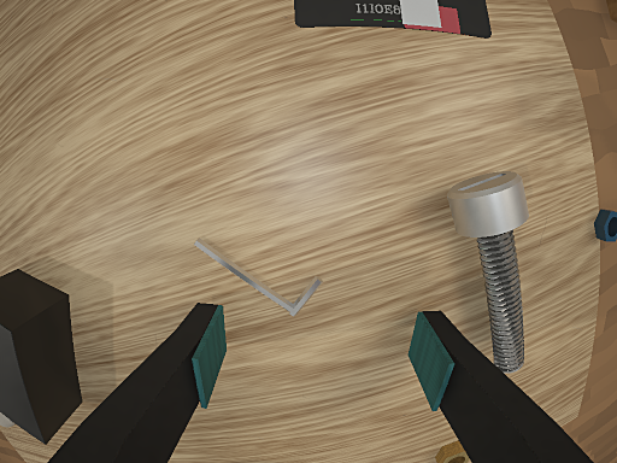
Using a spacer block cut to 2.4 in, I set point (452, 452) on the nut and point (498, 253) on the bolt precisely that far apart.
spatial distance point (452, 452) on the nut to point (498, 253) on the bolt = 2.4 in.
